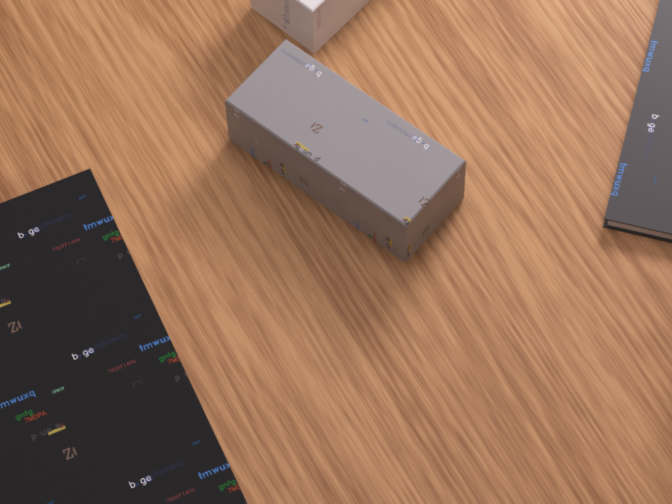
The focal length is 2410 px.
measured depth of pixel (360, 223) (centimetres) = 119.3
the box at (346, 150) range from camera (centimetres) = 117.9
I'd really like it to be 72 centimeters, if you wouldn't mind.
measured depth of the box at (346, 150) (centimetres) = 117.9
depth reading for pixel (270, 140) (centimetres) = 119.2
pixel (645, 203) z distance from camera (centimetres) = 119.5
